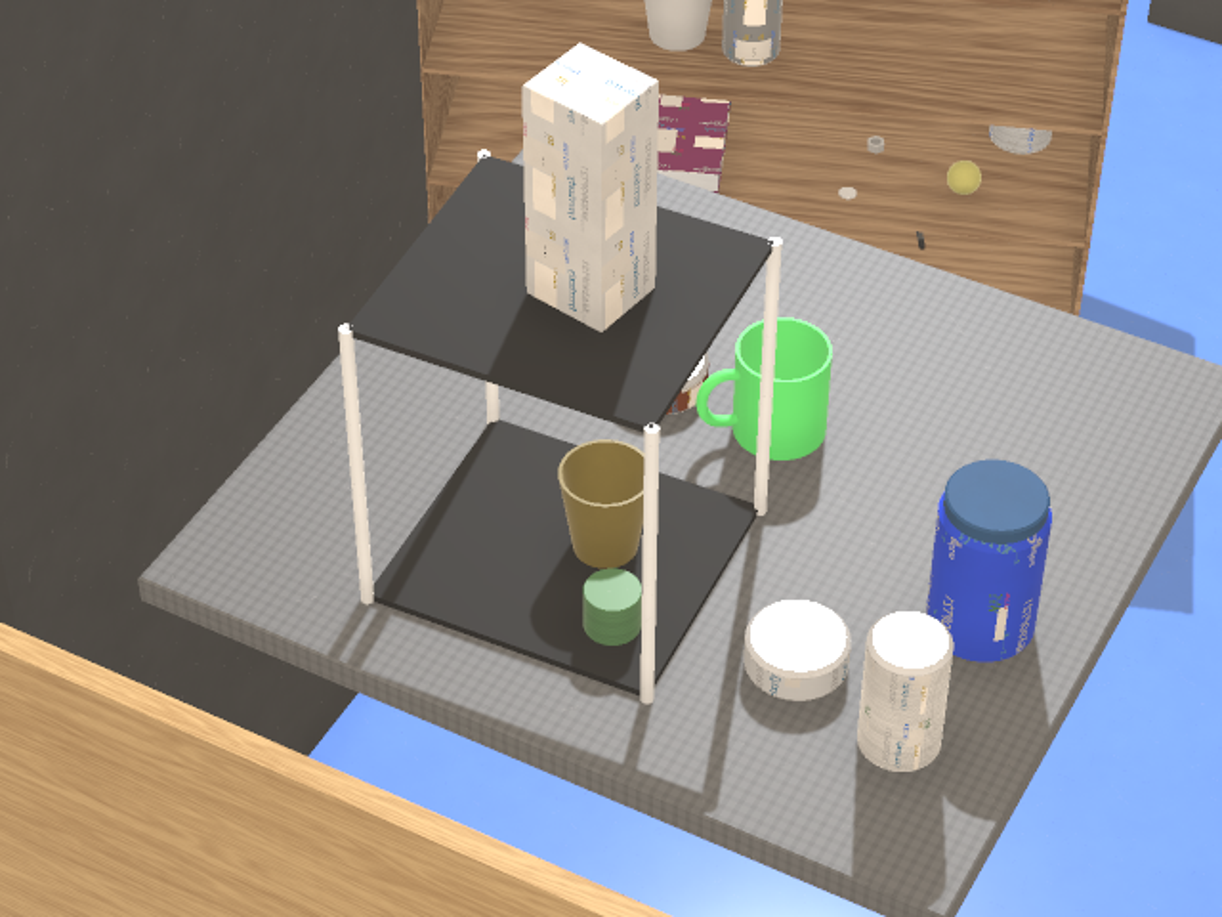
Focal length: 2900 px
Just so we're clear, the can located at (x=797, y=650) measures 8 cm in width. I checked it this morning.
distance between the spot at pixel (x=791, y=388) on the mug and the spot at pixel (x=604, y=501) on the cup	18 cm
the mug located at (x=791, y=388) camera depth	240 cm
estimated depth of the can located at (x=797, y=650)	226 cm
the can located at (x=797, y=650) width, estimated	8 cm
